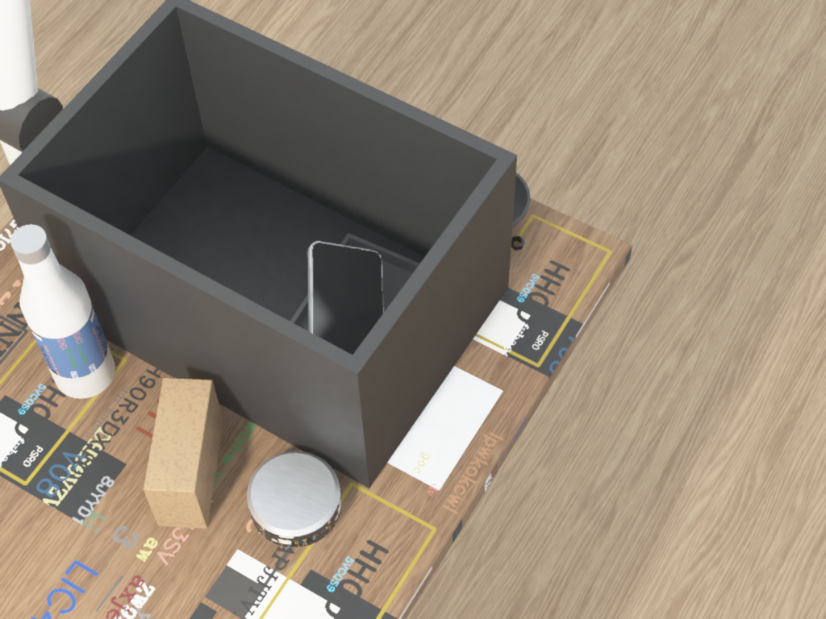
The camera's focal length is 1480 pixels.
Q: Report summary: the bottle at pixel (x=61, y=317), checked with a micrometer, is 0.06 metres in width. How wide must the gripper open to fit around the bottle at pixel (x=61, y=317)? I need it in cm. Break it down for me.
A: Physical size ≈ 6.0 cm (your figure)
There's nothing to calculate: the width is 6.0 cm.
